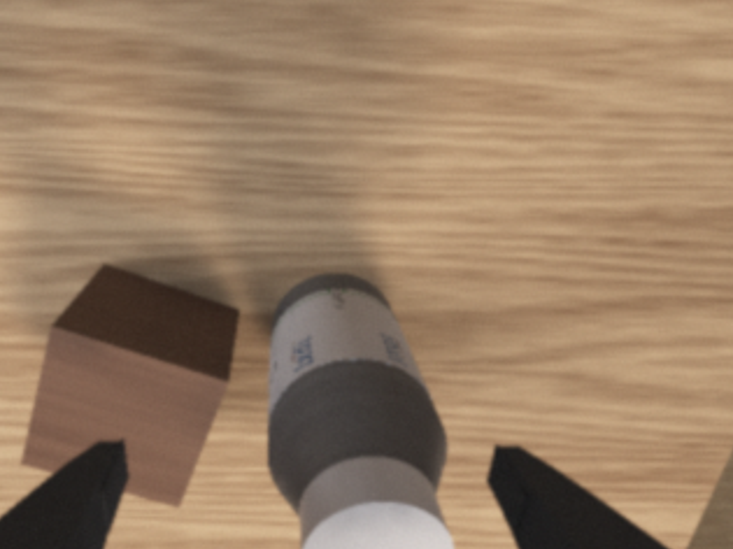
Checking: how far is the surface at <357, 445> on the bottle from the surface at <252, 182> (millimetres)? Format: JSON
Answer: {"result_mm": 96}
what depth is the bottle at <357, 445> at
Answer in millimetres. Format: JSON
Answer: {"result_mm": 115}
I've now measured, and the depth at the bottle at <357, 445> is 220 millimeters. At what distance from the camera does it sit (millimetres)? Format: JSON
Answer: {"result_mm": 220}
